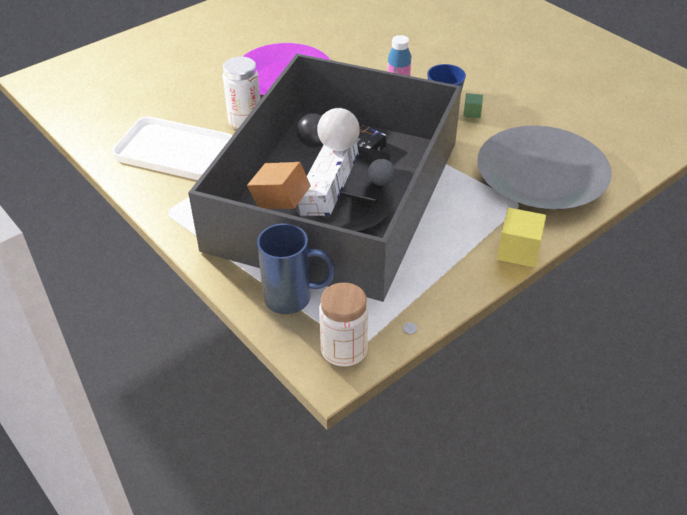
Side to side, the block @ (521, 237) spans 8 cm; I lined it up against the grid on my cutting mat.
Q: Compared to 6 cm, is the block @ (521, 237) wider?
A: yes
